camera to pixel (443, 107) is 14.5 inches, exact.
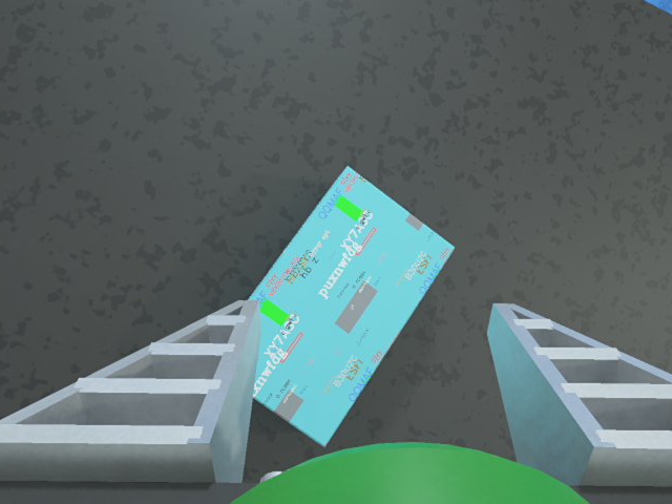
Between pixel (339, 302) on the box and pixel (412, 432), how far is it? Around 4.2 inches
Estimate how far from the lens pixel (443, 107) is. 14.5 inches
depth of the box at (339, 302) Around 11.6 inches
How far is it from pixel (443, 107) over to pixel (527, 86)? Around 2.7 inches
